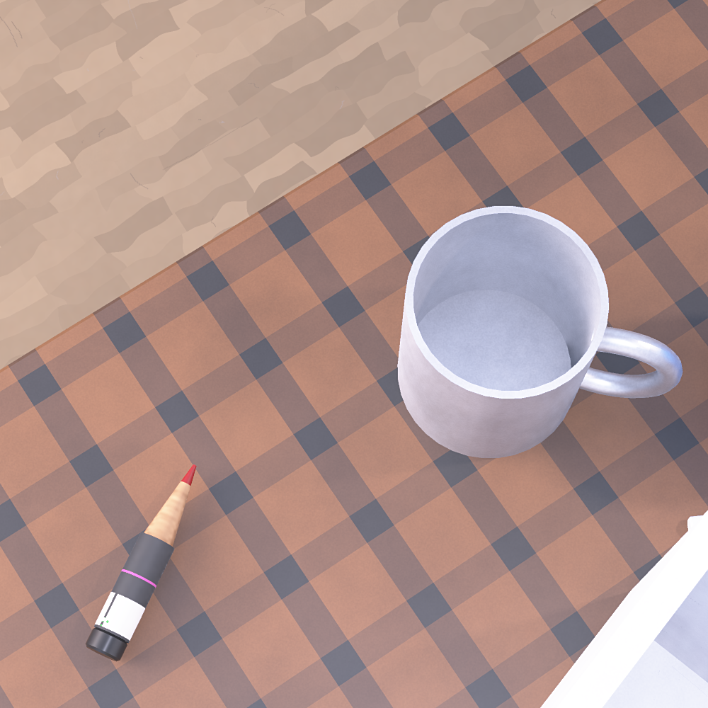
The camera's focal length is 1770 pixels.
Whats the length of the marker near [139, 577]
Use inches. 3.4
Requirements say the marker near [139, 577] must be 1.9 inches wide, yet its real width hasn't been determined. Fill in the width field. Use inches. 0.6
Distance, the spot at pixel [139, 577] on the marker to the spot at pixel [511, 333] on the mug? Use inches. 7.5
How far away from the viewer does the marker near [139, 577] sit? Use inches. 28.5
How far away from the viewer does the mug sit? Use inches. 30.3
